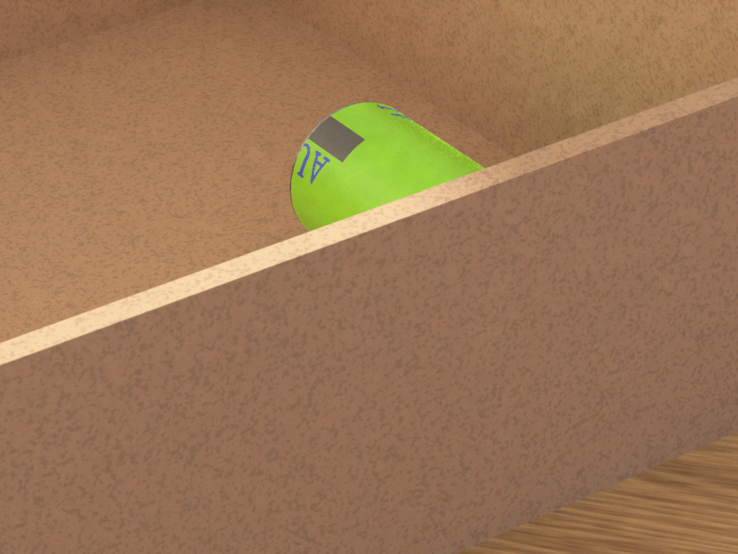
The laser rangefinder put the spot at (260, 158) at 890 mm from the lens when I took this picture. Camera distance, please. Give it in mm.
The z-distance from the camera to the spot at (260, 158) is 890 mm.
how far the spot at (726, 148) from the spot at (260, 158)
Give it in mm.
A straight line from the spot at (726, 148) to the spot at (260, 158) would be 232 mm long.
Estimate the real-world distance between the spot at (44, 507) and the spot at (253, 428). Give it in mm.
As the crow flies, the spot at (44, 507) to the spot at (253, 428) is 55 mm.
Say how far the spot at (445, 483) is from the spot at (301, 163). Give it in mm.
A string stretched from the spot at (445, 483) to the spot at (301, 163) would measure 156 mm.
